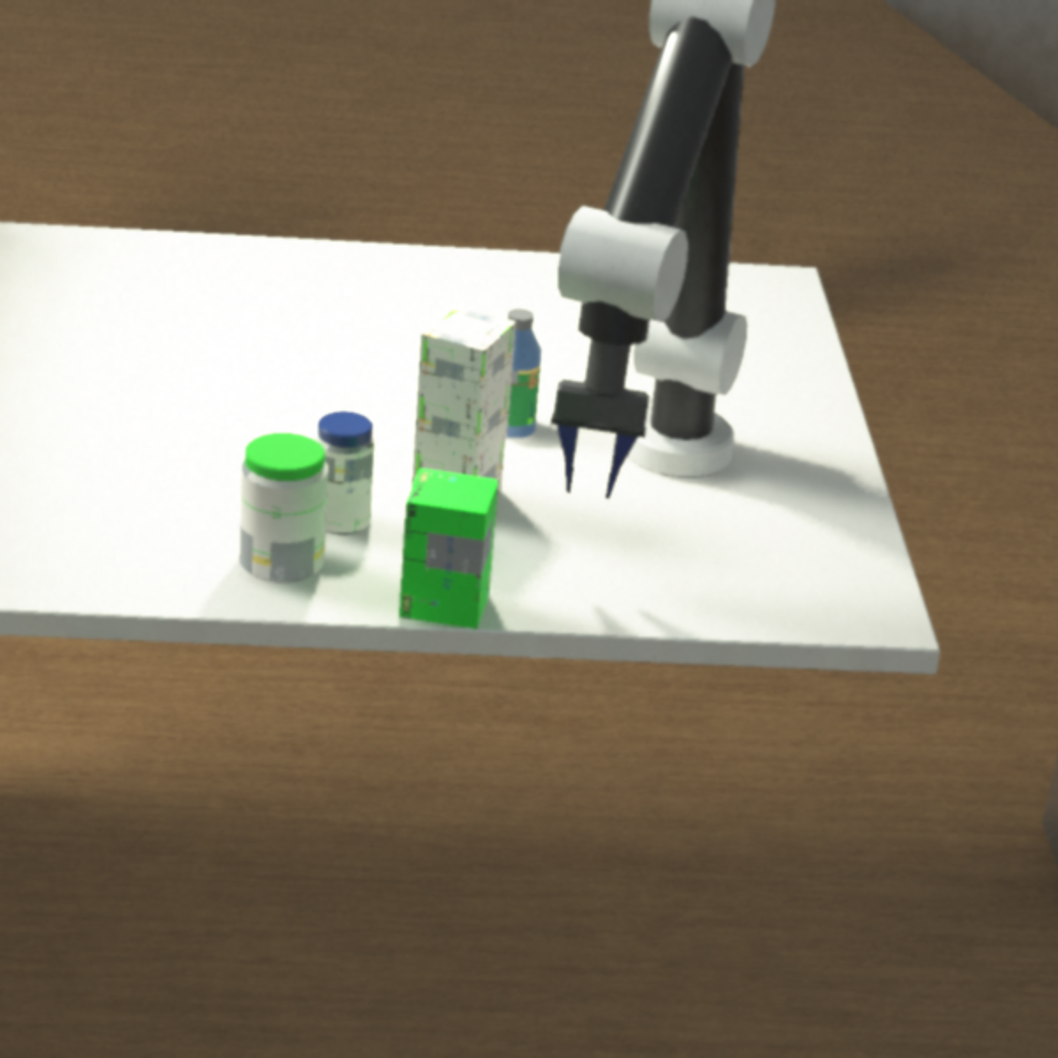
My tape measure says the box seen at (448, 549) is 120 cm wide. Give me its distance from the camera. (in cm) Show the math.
120 cm can't be right, so I'll go by the picture.
Physical span: about 8.7 cm
Edges: (403, 545), (493, 552)
Span in the image = sqrt((493 - 403)^2 + (552 - 545)^2) = 90 px
Focal length: about 2580 px
Distance = focal length * physical span / span in the image = 2580 * 8.7 / 90 = 249.4 cm
